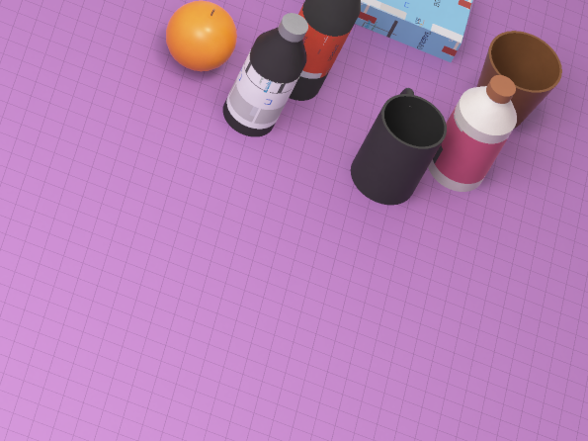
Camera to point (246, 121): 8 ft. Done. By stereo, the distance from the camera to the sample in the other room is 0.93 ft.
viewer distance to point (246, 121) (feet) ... 8
